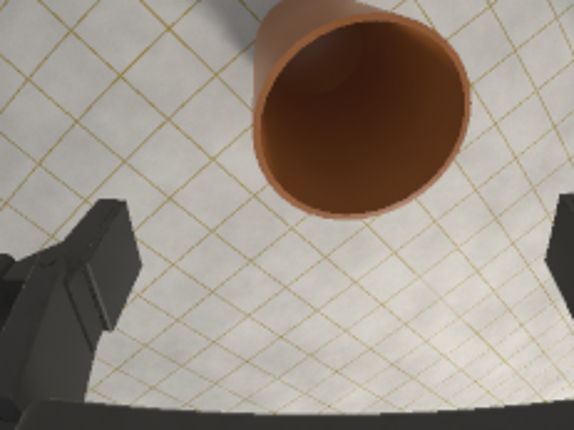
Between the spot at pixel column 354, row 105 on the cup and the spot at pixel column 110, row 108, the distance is 5.3 inches.
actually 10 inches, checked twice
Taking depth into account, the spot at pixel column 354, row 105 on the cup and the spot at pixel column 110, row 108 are 10 inches apart.
